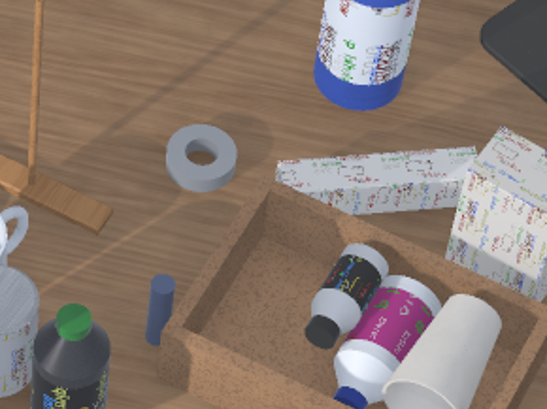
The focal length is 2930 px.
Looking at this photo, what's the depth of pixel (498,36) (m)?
2.91
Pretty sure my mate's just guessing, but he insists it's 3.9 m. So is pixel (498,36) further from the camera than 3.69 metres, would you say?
nope
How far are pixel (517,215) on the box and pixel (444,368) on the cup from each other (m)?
0.16
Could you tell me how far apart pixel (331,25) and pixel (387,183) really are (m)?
0.16
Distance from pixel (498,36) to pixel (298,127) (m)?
0.23
